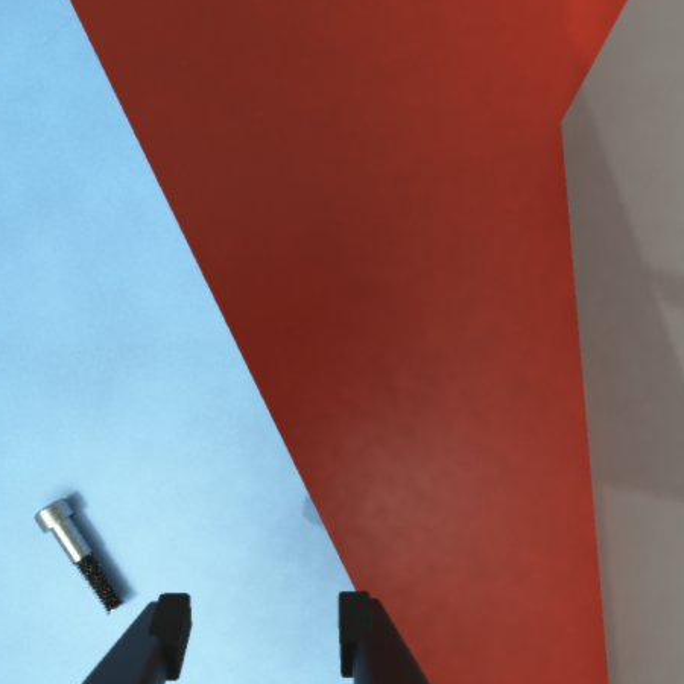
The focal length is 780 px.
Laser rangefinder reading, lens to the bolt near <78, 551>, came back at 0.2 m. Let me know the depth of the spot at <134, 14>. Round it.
1.17 m.
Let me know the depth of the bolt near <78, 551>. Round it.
0.2 m.
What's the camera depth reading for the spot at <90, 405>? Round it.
0.21 m.
